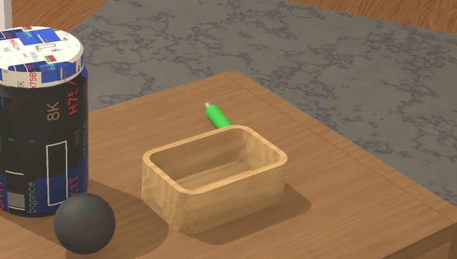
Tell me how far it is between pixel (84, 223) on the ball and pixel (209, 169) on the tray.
14.3 cm
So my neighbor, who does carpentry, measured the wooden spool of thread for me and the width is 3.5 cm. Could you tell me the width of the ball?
3.9 cm
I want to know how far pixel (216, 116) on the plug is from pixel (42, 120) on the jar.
19.5 cm
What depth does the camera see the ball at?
61.2 cm
